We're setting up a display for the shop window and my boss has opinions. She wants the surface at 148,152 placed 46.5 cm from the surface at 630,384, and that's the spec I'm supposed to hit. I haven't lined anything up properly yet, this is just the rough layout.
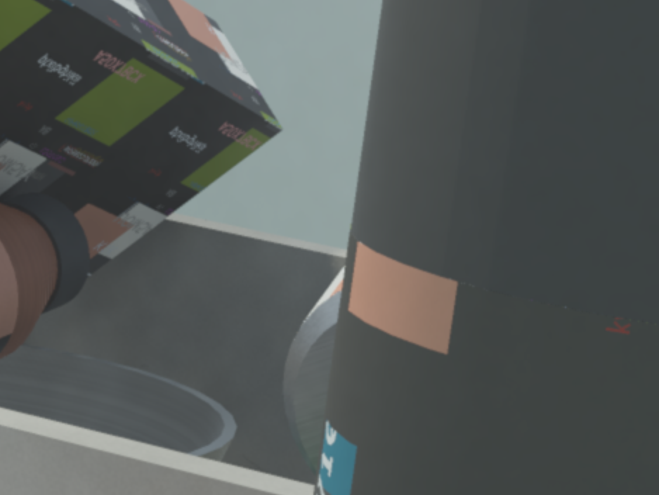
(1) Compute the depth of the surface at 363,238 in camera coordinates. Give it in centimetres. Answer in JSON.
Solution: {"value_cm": 34.3}
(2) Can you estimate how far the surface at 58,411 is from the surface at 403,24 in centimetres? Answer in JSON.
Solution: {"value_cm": 44.6}
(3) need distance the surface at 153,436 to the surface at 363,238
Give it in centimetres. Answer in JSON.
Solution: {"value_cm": 41.3}
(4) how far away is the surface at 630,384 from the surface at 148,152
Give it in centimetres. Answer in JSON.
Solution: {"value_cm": 44.2}
